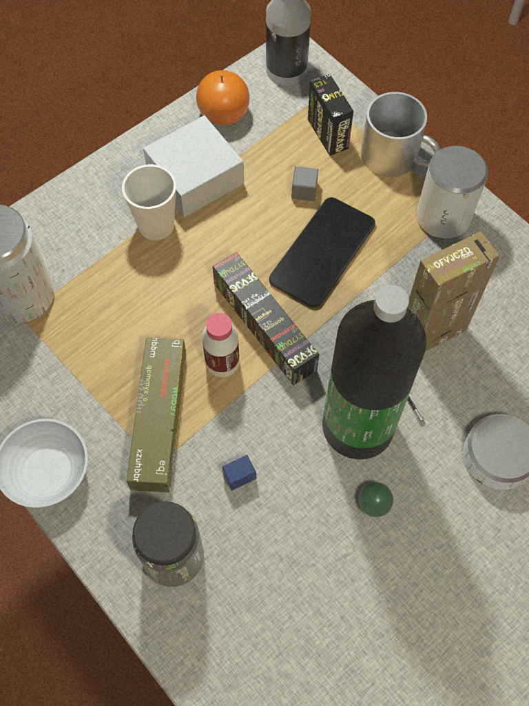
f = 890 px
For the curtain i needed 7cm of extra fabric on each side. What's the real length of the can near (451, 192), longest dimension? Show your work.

Depth ≈ 115.8 cm
Edge pixels: (436, 236), (466, 146)
Size in the image = √((466 − 436)² + (236 − 146)²) = 95 px
Physical size = depth × size in the image ÷ focal length = 115.8 × 95 ÷ 890 = 12.4 cm
